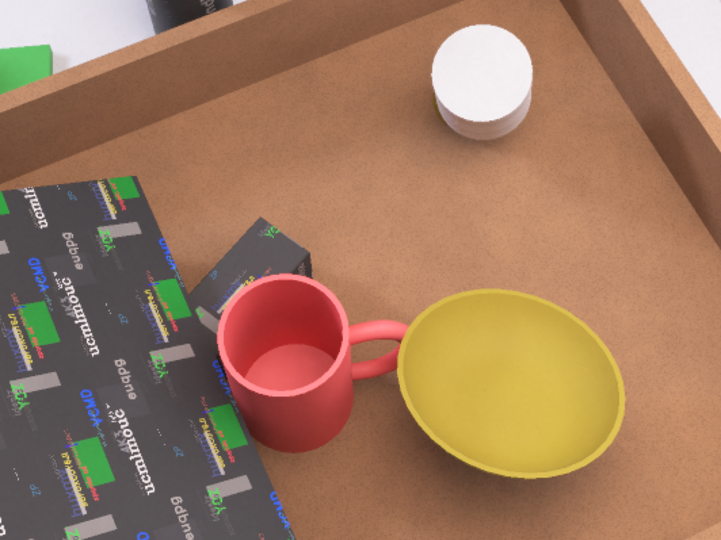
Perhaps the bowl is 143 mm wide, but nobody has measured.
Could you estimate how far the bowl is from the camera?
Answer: 725 mm
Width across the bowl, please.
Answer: 119 mm
